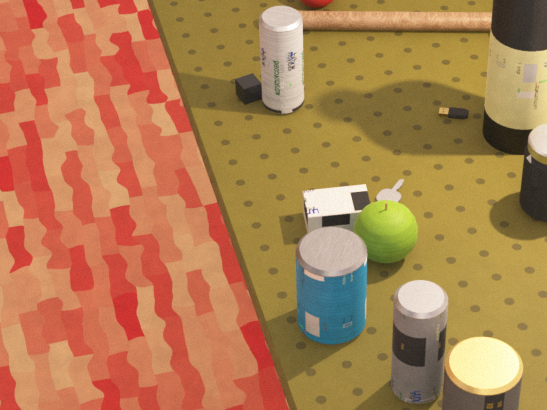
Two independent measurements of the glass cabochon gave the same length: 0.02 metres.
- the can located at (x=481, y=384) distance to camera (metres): 1.4
